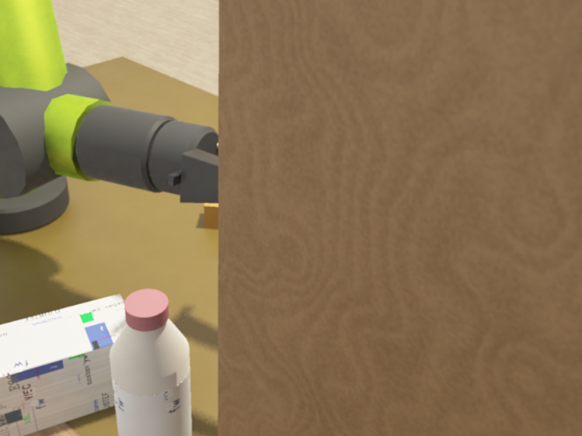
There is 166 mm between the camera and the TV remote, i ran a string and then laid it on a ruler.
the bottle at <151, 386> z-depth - 469 mm
